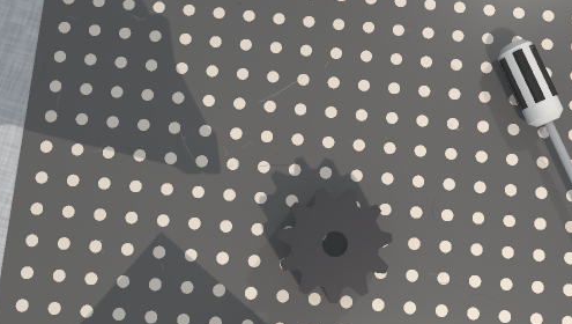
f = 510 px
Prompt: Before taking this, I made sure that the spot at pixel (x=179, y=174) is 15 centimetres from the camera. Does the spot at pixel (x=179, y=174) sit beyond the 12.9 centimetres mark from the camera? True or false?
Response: True

